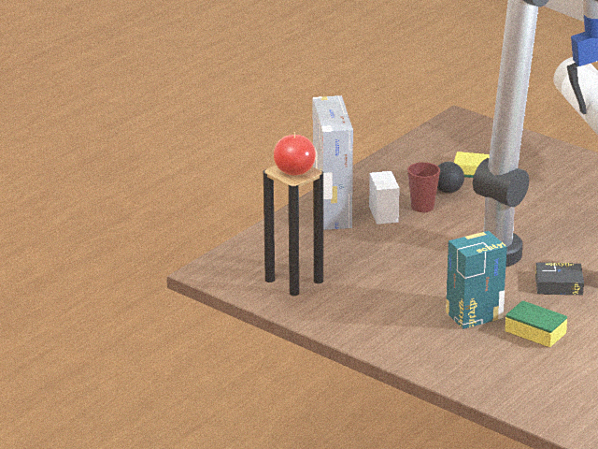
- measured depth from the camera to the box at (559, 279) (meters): 3.66
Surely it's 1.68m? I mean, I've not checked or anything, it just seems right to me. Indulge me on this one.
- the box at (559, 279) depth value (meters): 3.66
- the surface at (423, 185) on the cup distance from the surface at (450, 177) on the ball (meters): 0.09
